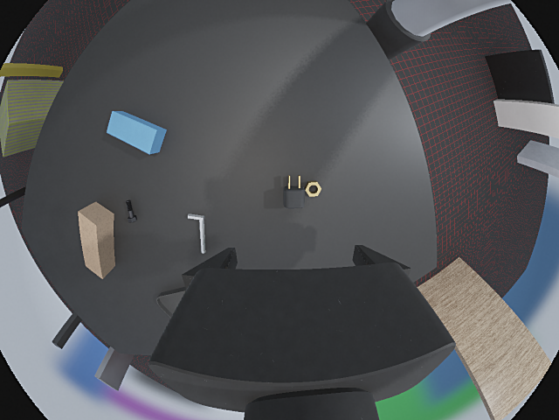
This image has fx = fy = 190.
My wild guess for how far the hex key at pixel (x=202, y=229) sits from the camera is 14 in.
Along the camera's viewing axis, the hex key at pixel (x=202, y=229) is 11 in out.
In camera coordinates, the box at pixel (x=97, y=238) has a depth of 9.3 in.
